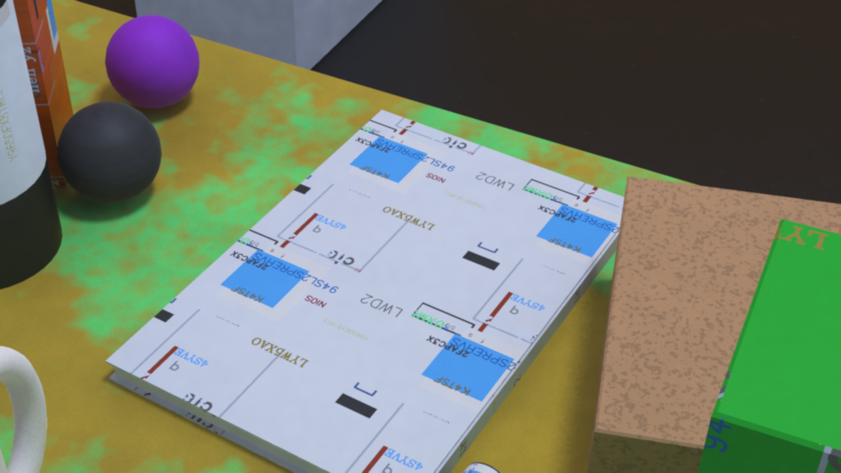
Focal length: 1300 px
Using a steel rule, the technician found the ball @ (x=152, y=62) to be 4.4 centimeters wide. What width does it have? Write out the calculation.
Real span = 4.4 cm, as given
Answer: 4.4 cm
